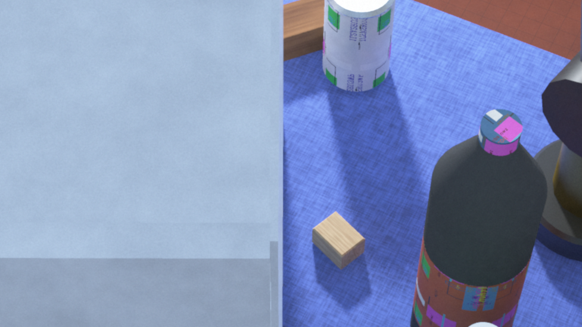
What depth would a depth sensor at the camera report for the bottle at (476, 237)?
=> Approx. 1124 mm.
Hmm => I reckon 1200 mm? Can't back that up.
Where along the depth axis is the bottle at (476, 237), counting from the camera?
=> Approx. 1124 mm.
